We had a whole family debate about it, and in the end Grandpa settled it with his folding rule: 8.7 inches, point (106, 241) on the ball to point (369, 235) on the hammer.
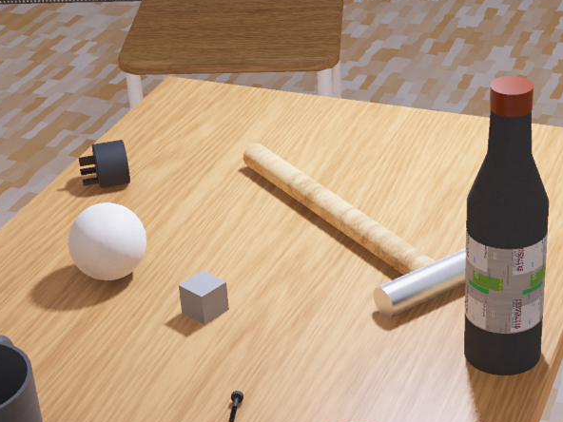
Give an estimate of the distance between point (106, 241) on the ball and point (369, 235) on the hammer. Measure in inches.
8.7 inches
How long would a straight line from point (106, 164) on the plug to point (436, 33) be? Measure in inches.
approximately 100.9 inches
